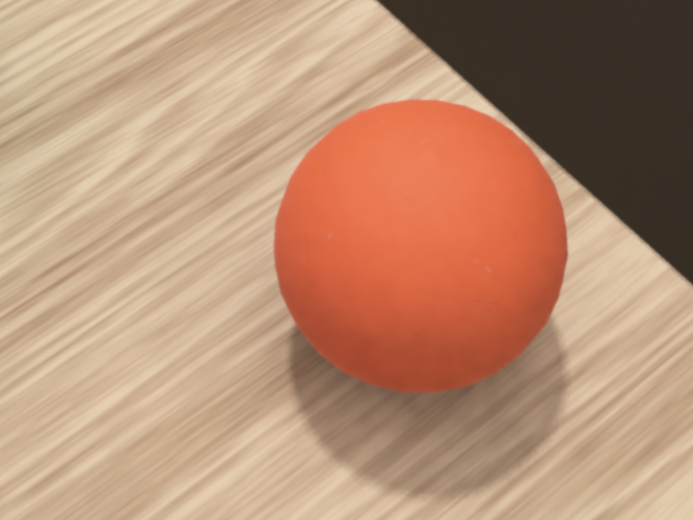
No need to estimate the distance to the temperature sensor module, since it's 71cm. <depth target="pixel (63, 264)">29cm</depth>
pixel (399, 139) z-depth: 24cm
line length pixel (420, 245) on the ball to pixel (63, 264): 9cm
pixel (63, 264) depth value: 29cm
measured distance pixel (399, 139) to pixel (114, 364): 8cm
